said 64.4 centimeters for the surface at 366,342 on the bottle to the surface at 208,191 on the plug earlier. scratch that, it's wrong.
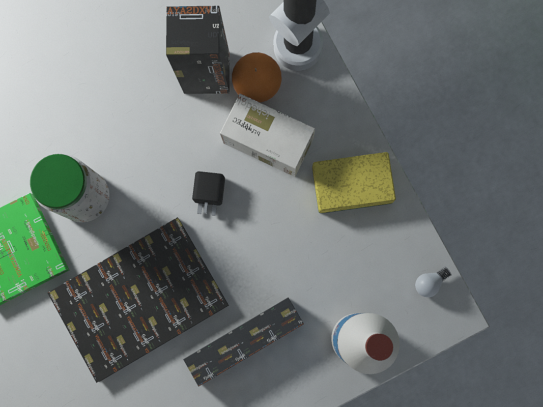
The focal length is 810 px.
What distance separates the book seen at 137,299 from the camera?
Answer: Somewhere near 120.8 centimeters.
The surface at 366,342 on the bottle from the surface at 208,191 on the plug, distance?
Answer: roughly 39.2 centimeters
